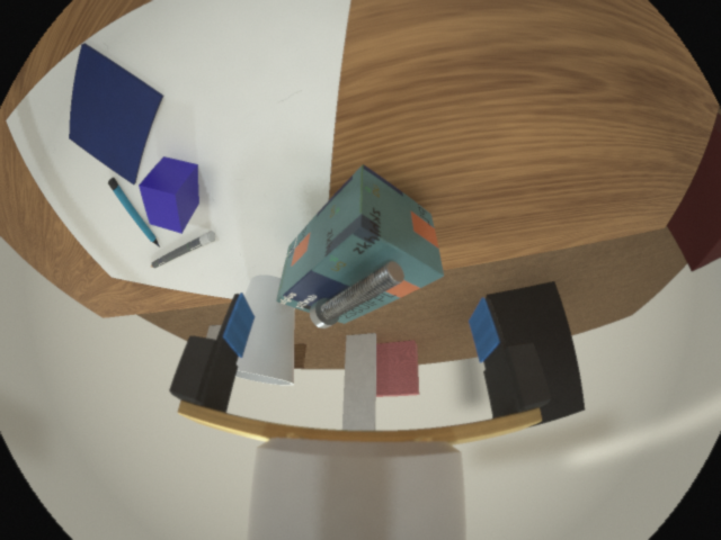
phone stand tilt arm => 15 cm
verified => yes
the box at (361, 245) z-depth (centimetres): 11.5
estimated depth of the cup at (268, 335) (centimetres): 20.2
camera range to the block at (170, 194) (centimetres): 10.9
